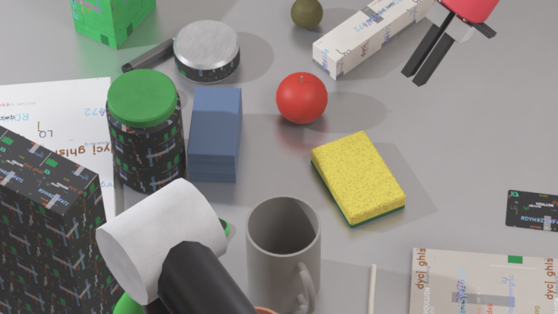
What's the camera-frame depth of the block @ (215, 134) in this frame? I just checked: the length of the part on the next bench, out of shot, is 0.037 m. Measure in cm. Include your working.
True span ≈ 11.8 cm
Edge pixels: (209, 181), (219, 87)
Span in pixels = √((219 − 209)² + (181 − 87)²) = 95 px
Focal length ≈ 1530 px
Depth = focal length × true span ÷ span in pixels = 1530 × 11.8 ÷ 95 = 190.0 cm
